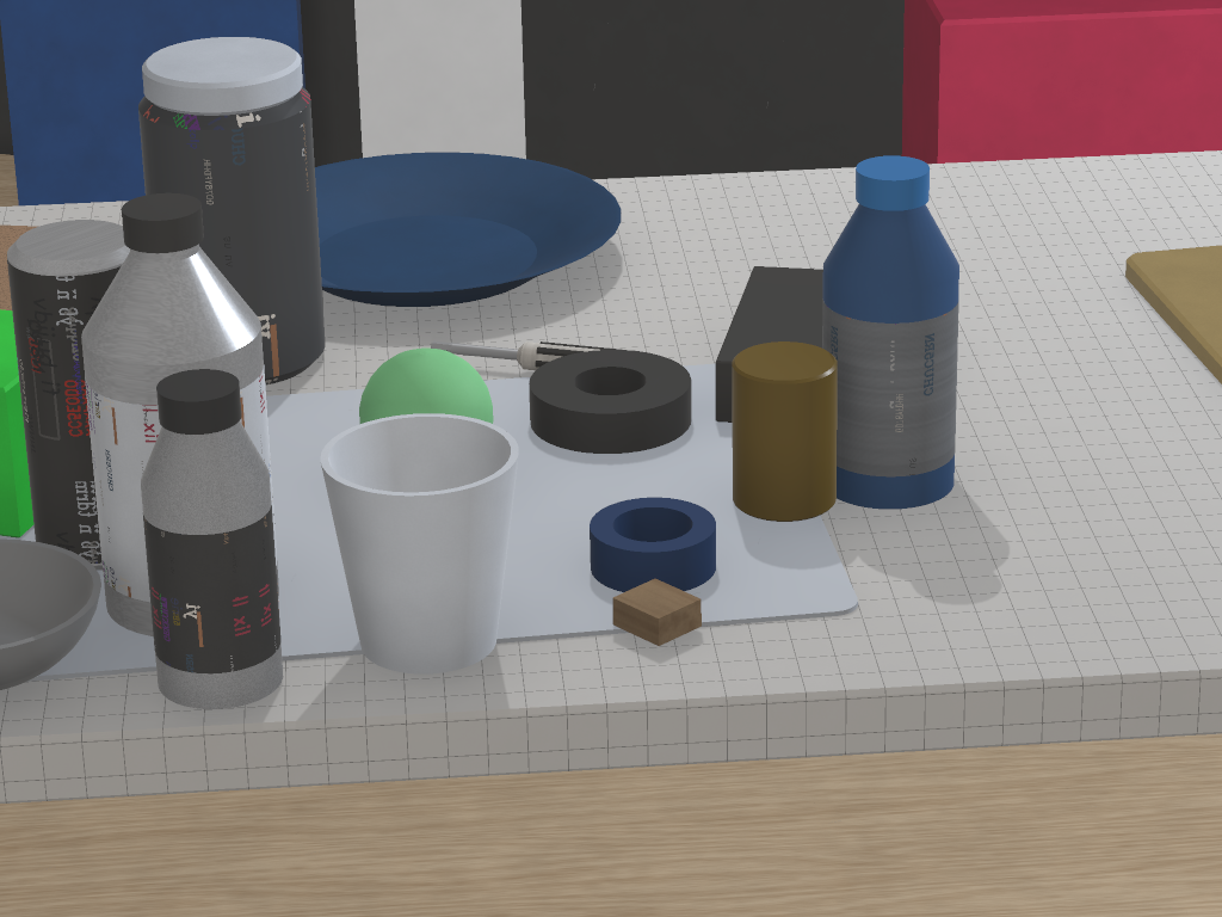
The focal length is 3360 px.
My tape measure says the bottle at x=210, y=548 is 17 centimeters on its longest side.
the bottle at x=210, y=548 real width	6 centimeters
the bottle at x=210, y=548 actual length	17 centimeters
